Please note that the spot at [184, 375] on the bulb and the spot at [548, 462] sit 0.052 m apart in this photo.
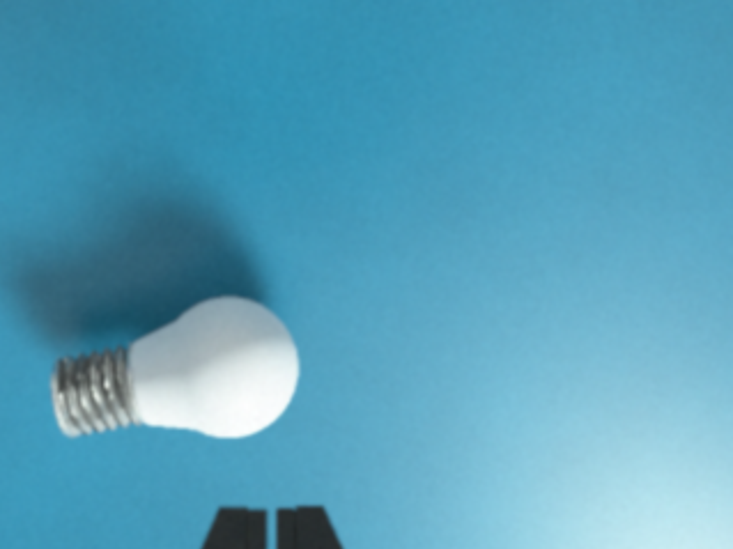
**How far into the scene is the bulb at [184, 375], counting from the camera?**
The depth is 0.132 m.

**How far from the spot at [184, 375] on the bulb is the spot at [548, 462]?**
0.052 m, going by the figure you gave.

